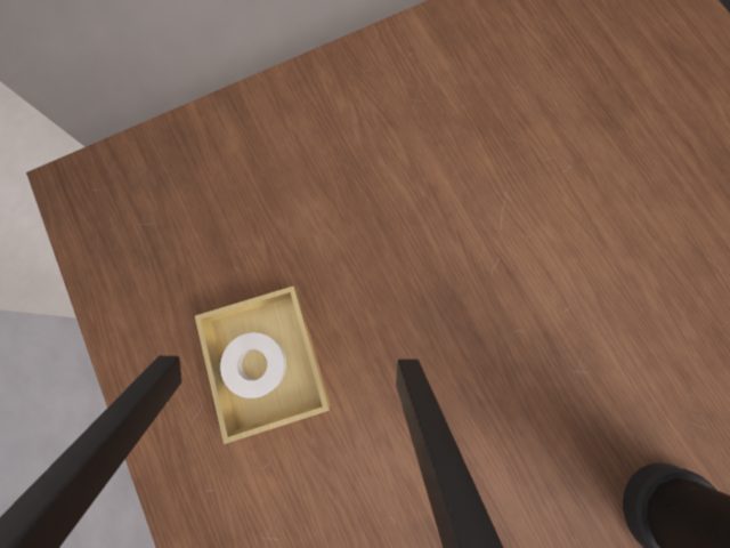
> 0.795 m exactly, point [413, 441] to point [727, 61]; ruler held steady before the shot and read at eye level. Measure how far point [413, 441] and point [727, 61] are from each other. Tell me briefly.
From point [413, 441] to point [727, 61] it is 0.795 m.
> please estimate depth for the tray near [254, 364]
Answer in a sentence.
The z-distance from the camera to the tray near [254, 364] is 0.461 m.
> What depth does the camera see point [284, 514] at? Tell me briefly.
The depth at point [284, 514] is 0.434 m.
